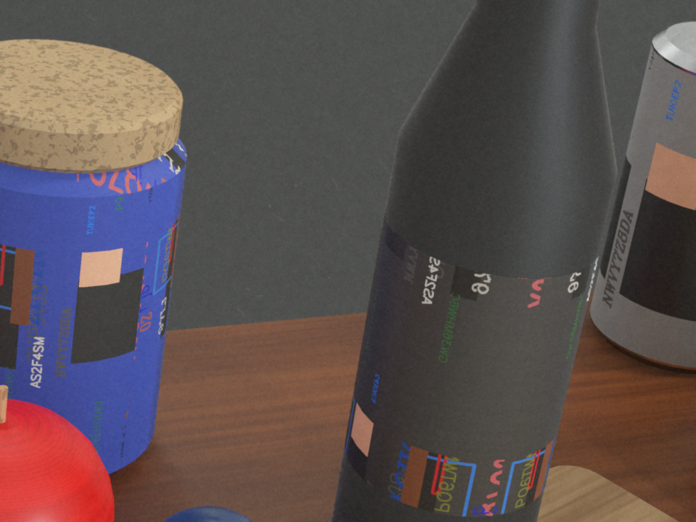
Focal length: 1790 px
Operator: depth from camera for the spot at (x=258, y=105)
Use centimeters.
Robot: 262.5 centimeters
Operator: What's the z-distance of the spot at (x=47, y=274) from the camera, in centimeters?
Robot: 51.3 centimeters
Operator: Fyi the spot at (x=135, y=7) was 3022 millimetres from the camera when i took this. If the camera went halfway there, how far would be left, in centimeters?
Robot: 151.1 centimeters
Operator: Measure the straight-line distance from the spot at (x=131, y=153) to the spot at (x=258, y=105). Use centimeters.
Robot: 218.4 centimeters
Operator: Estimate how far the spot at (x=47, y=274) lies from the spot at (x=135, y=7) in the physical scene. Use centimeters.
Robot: 254.6 centimeters
